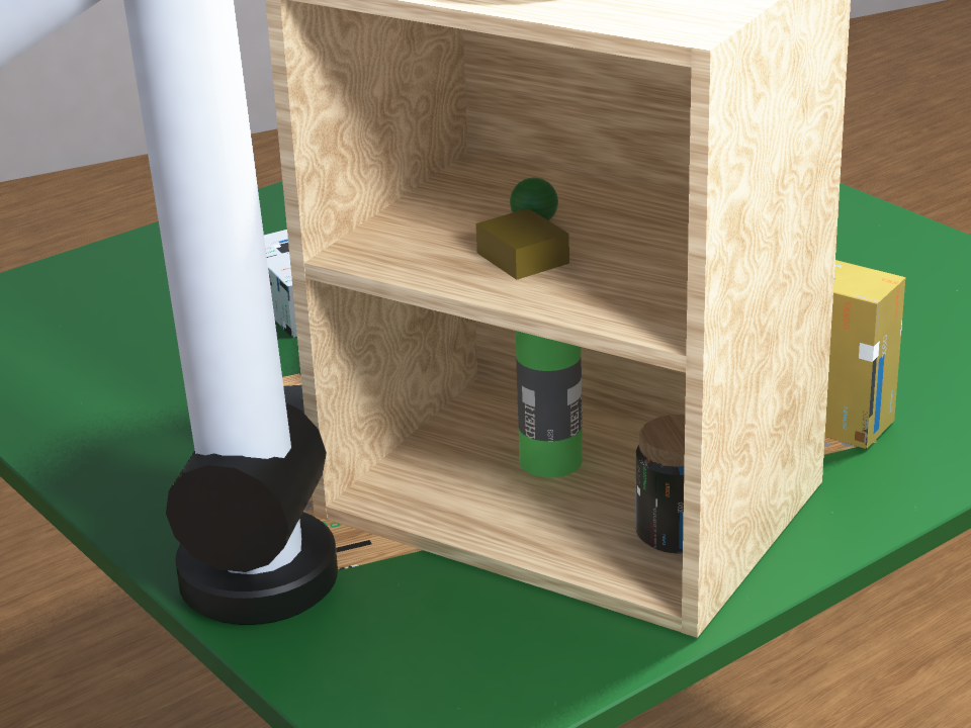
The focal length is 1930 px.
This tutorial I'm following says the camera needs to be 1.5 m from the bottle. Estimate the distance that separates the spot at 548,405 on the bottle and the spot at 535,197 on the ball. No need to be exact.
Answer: 0.2 m.
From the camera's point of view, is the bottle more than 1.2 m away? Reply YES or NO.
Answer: YES.
